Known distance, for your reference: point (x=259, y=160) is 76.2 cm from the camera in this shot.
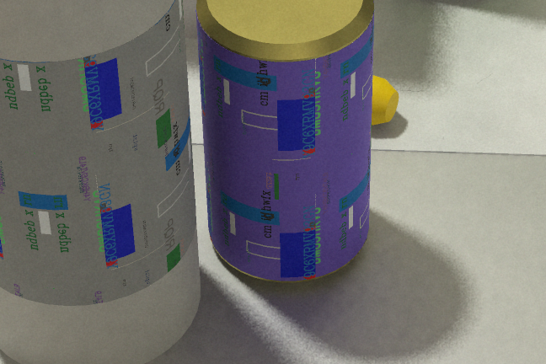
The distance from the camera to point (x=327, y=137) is 75.6 cm.
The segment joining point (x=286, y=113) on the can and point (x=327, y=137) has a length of 2.4 cm.
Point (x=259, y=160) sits 76.2 cm from the camera.
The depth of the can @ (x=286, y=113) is 74.2 cm.
